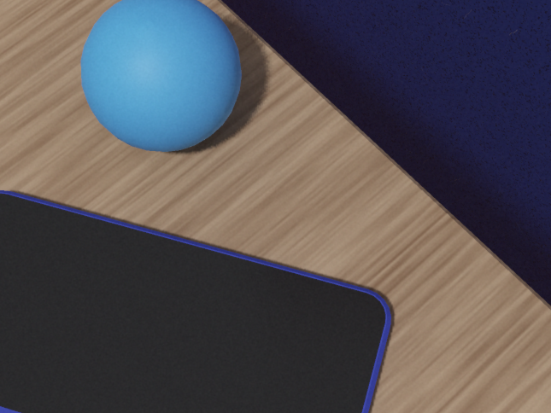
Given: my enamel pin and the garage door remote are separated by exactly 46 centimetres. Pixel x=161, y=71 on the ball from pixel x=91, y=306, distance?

8.4 centimetres.

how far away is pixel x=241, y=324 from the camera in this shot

28.9 centimetres.

